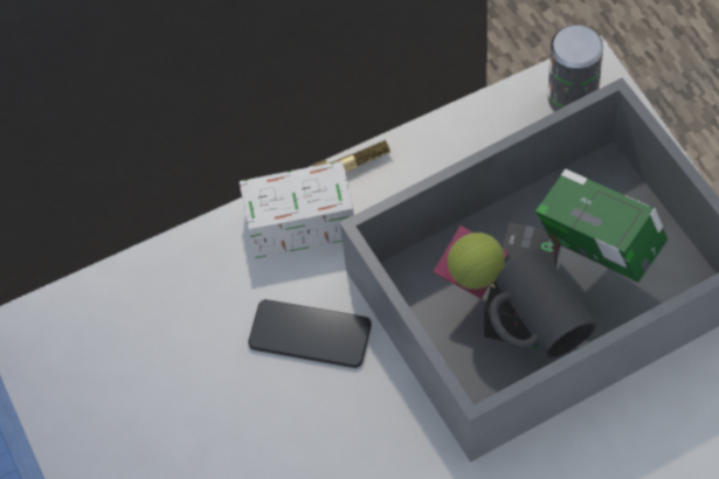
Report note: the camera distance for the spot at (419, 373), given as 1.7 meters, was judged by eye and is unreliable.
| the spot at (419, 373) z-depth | 2.15 meters. |
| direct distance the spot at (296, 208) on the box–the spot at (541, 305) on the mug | 0.35 meters. |
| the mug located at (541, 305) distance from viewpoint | 2.07 meters. |
